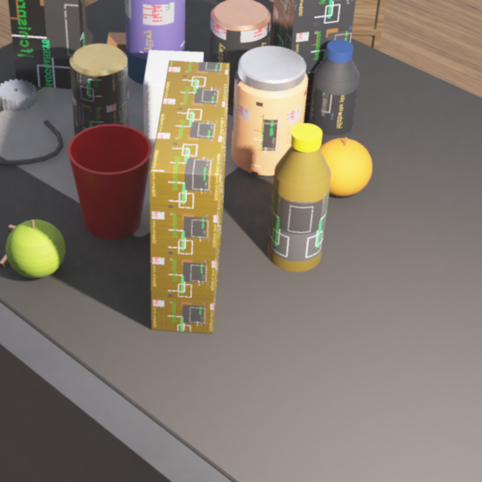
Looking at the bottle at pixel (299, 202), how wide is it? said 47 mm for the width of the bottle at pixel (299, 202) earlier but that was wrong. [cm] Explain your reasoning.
Distance from the camera: about 113.8 cm
Edge pixels: (272, 194), (328, 200)
Size in pixels = sqrt((328 - 272)^2 + (200 - 194)^2) = 56 px
Focal length: about 1120 px
Real size = distance from the camera * size in pixels / focal length = 113.8 * 56 / 1120 = 5.7 cm
